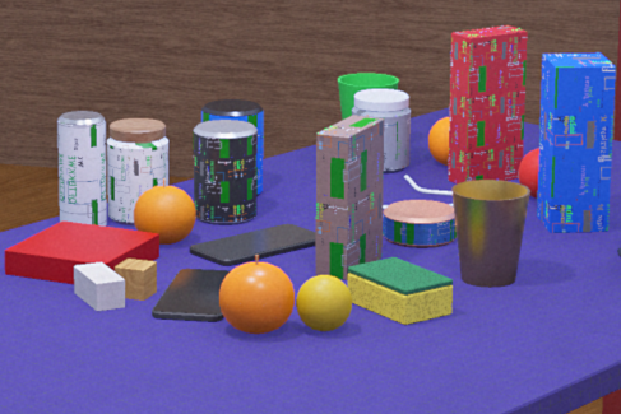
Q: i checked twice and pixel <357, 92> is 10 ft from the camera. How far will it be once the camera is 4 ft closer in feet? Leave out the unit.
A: 6
